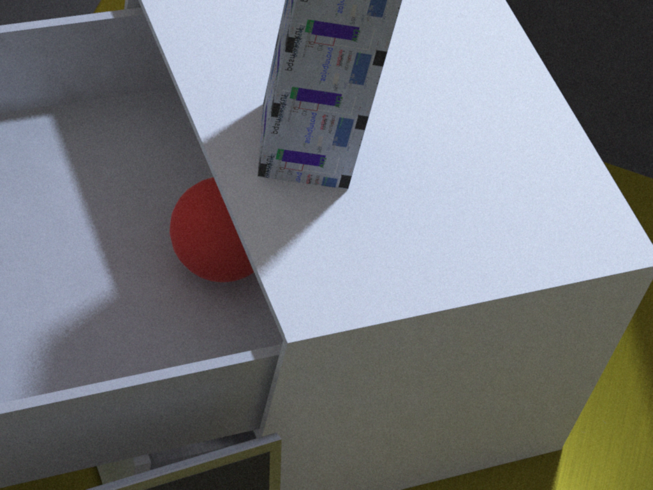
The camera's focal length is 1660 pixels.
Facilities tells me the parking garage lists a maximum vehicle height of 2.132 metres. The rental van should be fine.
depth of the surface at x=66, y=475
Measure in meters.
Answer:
1.324
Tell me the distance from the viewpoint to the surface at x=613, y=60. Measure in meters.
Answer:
1.886
